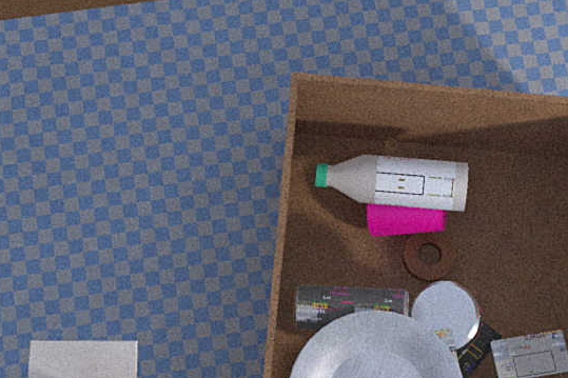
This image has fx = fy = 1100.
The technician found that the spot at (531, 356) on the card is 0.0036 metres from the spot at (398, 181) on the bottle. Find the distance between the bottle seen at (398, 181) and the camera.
Roughly 1.35 metres.
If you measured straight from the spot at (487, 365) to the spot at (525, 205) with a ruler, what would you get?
Roughly 0.22 metres.
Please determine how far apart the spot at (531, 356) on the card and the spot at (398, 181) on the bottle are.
It looks closer to 0.26 metres, so I'd double-check that 0.0036 metres.
